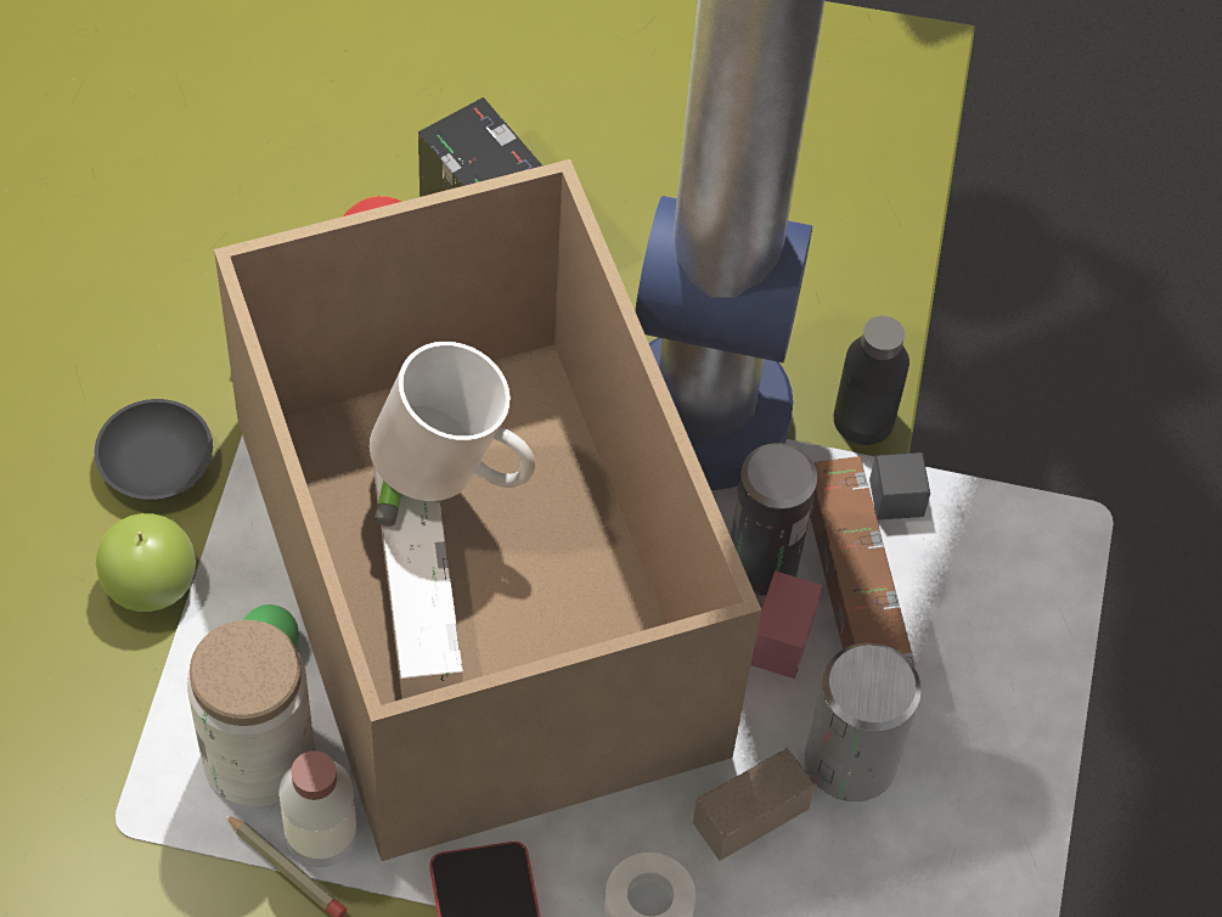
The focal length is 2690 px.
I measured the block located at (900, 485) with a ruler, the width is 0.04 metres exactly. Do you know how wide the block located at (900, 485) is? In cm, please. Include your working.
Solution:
True span ≈ 4.0 cm (as stated)
So the width is 4.0 cm.
